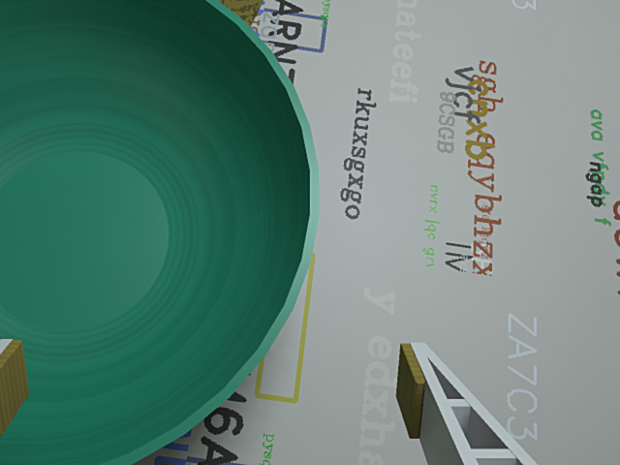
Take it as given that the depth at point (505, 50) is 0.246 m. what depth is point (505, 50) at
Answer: 0.246 m
